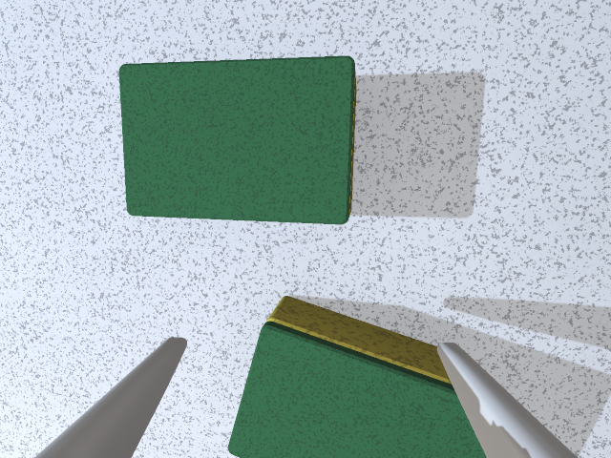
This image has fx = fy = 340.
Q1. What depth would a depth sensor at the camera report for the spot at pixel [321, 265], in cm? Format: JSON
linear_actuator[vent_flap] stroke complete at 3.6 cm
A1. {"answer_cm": 16.5}

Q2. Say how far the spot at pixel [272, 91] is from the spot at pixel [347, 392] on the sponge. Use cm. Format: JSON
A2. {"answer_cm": 11.7}

